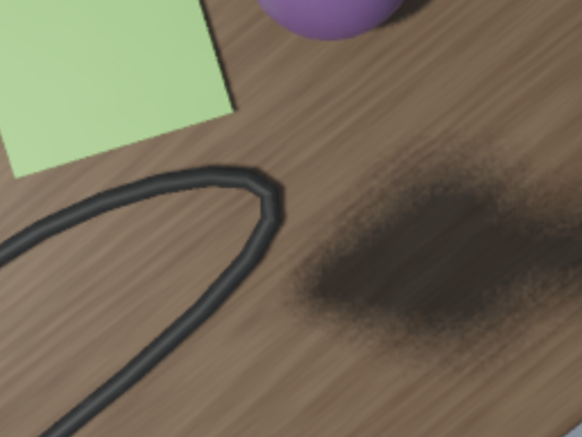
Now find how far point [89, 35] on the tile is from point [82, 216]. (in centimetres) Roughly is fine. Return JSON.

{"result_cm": 5}

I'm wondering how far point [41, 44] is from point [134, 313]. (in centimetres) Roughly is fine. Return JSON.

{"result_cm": 8}

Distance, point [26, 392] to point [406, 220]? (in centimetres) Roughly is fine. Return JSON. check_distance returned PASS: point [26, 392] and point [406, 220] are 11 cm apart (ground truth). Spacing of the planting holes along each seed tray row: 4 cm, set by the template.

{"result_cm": 11}

